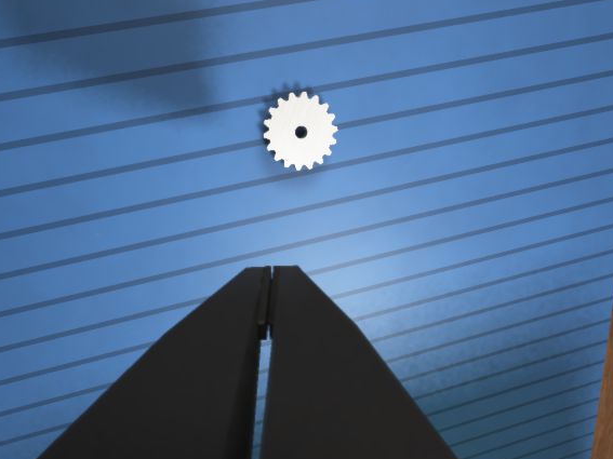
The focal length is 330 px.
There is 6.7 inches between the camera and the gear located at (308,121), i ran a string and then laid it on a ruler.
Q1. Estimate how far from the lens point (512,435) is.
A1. About 11.2 inches

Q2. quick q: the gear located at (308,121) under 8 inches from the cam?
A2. Yes

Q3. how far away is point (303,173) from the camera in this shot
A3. About 7.3 inches

